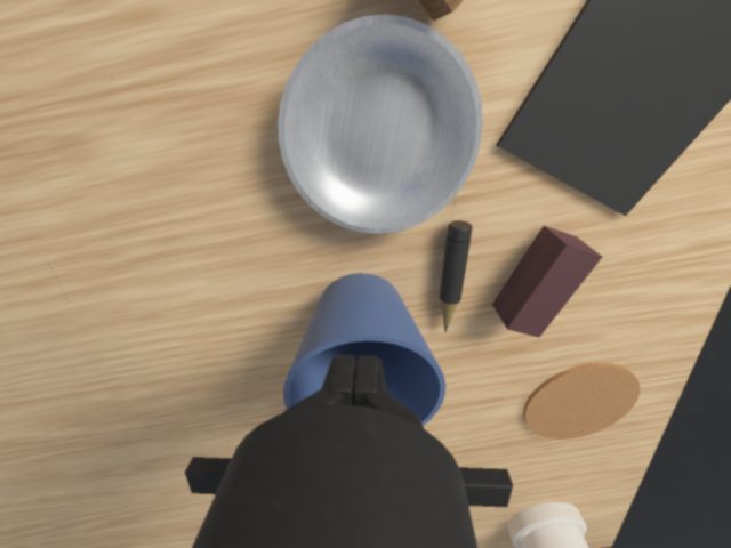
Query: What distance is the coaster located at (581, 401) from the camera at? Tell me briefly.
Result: About 31 cm from the camera.
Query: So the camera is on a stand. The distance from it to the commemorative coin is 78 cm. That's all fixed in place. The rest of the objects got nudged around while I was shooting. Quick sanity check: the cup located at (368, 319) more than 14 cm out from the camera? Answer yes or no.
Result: yes
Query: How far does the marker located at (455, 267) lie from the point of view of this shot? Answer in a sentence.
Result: I'd estimate 22 cm.
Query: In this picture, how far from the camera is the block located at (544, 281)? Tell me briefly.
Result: Around 21 cm.
